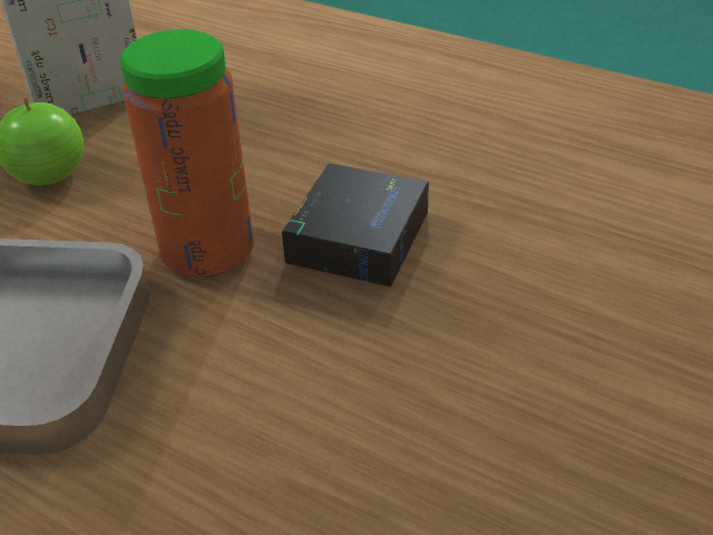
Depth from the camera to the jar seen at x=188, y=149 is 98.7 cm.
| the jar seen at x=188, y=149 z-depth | 98.7 cm |
